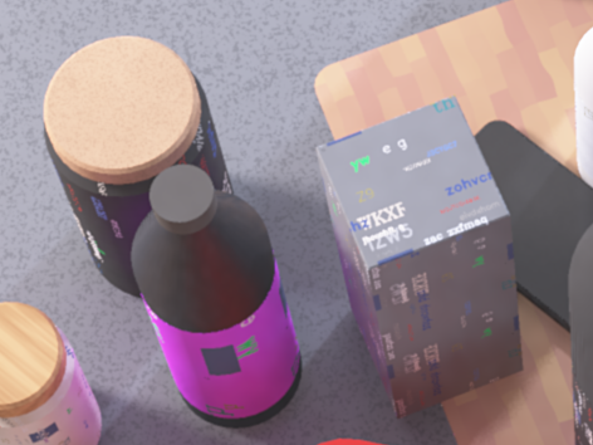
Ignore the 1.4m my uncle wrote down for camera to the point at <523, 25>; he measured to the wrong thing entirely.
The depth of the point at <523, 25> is 1.53m.
